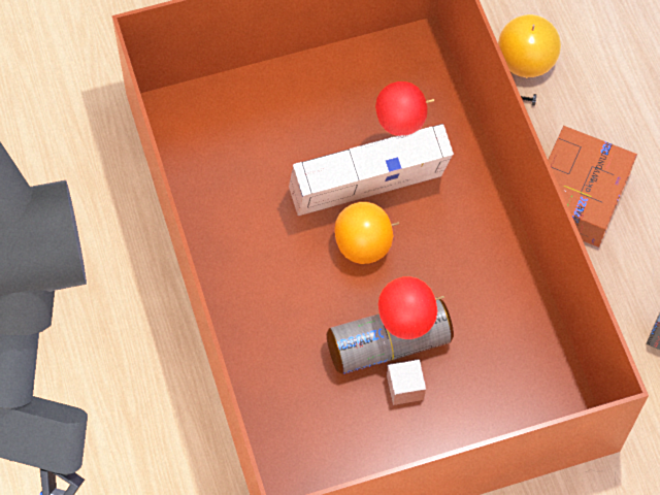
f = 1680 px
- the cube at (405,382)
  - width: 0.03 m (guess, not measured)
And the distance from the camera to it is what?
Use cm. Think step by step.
Actual size ≈ 3.7 cm
Opposite edges: (389, 385), (423, 379)
Size in pixels = √((423 − 389)² + (385 − 379)²) = 35 px
Distance from the camera = focal length × actual size ÷ size in pixels = 1680 × 3.7 ÷ 35 = 177.6 cm
